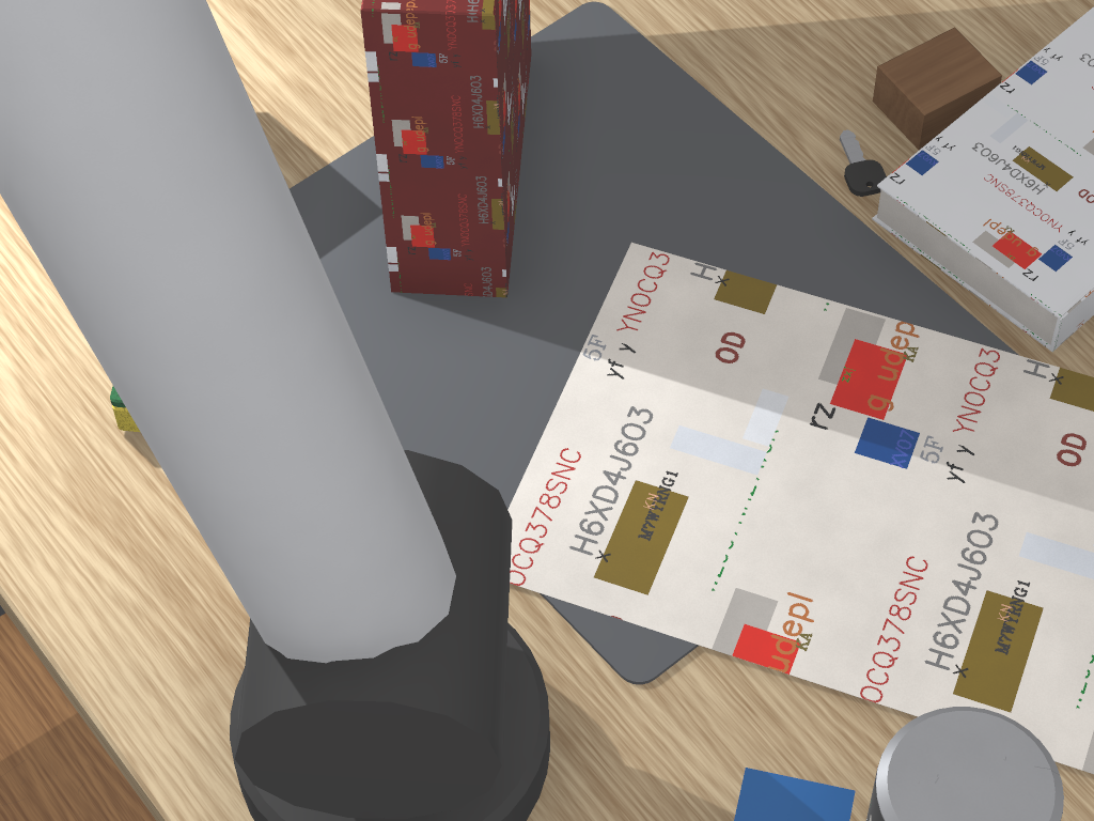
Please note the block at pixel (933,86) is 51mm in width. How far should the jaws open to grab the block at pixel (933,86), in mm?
51 mm.
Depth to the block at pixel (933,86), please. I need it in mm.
1129 mm.
